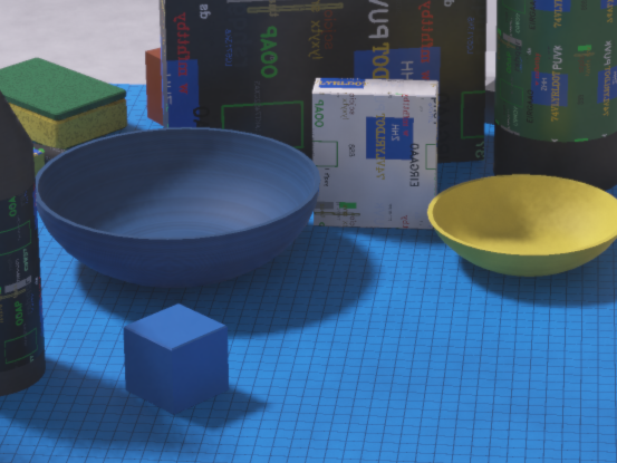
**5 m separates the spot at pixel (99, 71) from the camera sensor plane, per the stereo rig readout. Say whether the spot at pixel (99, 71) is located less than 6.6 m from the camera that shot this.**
yes

